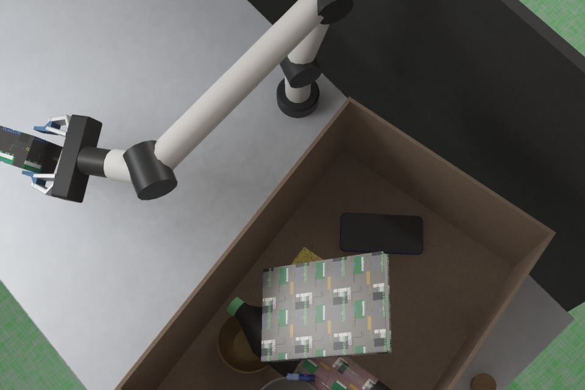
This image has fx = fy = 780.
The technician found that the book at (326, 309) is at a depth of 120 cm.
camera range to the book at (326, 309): 120 cm
